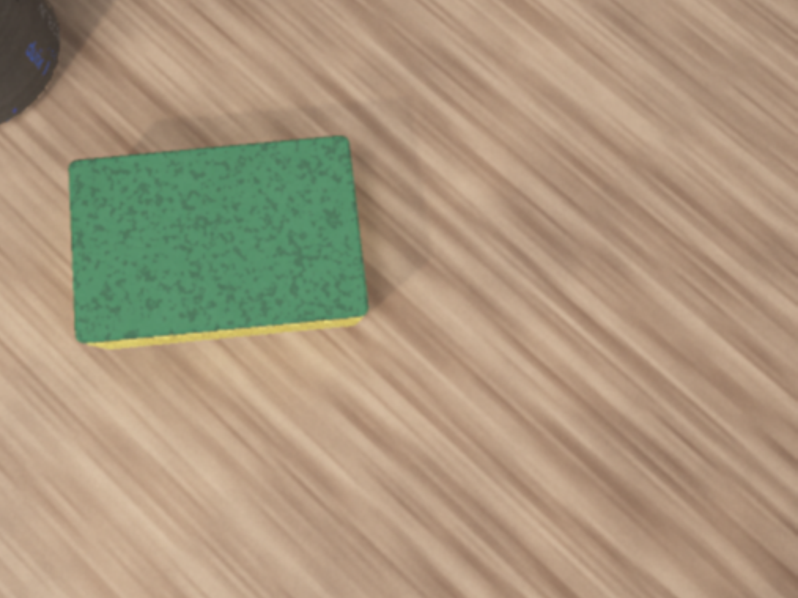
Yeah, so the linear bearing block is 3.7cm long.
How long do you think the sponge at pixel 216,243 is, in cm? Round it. 10
